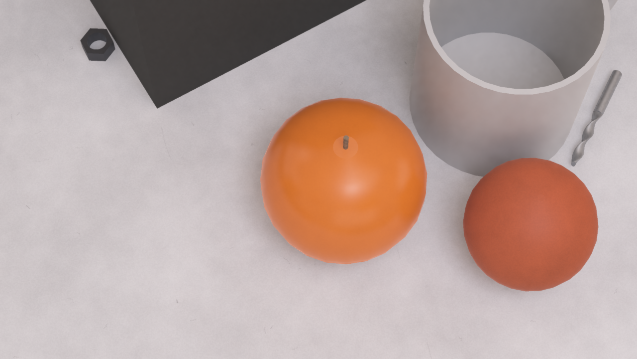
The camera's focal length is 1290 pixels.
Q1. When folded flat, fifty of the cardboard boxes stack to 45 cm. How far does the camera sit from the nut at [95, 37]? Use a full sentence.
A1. The camera sees the nut at [95, 37] at a depth of 72.1 cm.

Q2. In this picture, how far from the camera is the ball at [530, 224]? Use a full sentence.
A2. The camera is separated from the ball at [530, 224] by 61.1 cm.

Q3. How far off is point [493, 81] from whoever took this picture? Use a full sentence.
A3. The z-distance from the camera to point [493, 81] is 71.1 cm.

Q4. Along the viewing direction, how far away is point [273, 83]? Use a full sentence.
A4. Along the camera's viewing axis, point [273, 83] is 71.4 cm out.

